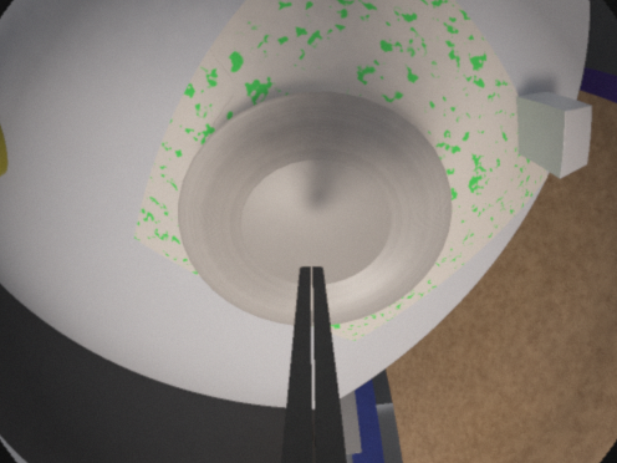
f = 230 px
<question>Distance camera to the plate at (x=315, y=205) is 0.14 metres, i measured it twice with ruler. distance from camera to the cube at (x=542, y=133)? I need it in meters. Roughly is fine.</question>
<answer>about 0.08 metres</answer>
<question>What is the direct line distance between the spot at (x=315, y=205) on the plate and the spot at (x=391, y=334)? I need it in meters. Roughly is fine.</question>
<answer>about 0.19 metres</answer>
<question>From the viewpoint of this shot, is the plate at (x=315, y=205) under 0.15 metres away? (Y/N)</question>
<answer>Y</answer>
